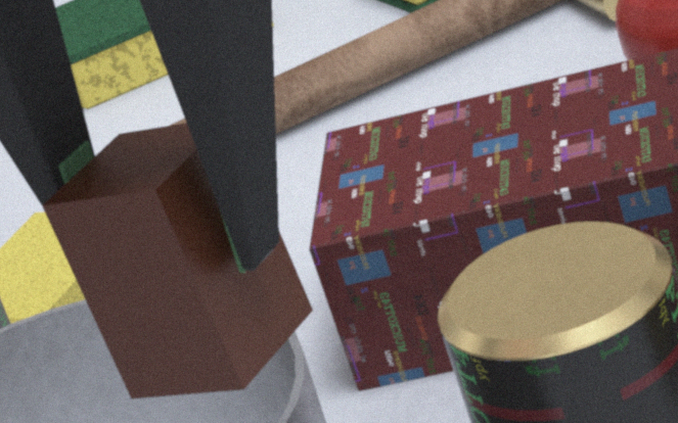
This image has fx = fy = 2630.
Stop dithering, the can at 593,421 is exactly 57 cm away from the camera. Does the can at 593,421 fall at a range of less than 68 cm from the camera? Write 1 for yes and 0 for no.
1

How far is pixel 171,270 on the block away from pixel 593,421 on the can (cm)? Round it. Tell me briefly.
I get 18 cm.

